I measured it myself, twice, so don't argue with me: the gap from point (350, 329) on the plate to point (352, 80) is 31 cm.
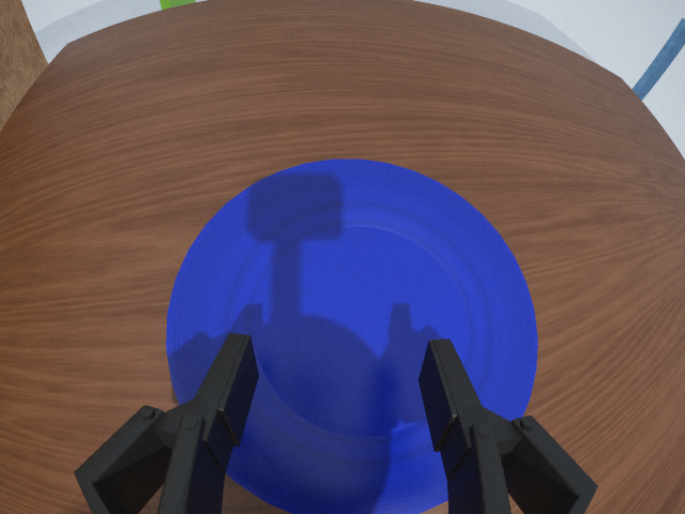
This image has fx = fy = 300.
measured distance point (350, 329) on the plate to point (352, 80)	31 cm
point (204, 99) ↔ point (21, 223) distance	27 cm
